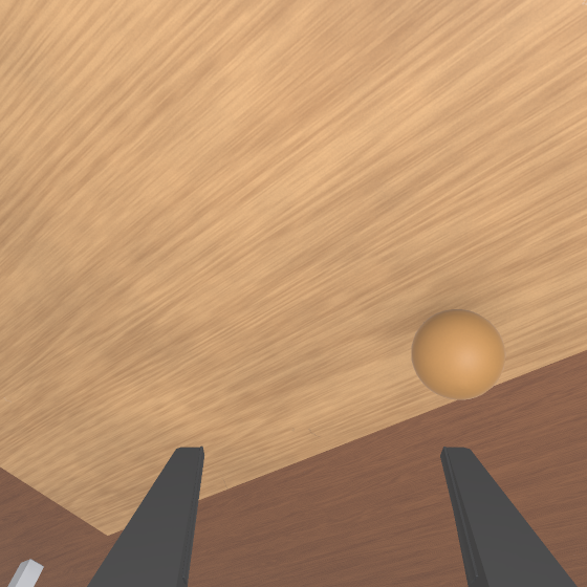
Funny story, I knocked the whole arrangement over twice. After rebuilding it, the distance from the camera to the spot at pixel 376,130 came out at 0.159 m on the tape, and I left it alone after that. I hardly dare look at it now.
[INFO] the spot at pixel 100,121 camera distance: 0.169 m
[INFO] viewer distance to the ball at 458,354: 0.17 m
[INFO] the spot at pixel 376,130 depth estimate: 0.159 m
